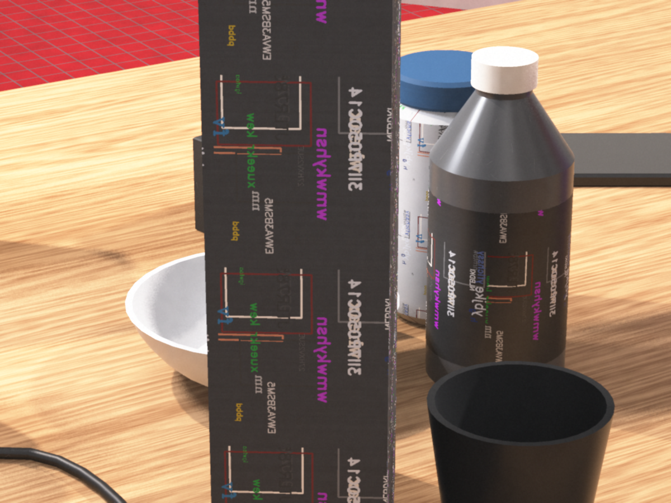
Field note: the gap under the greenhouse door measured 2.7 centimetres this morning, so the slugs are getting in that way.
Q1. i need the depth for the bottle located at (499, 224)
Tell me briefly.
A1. The depth of the bottle located at (499, 224) is 93 centimetres.

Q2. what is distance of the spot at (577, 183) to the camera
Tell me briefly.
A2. The depth of the spot at (577, 183) is 121.7 centimetres.

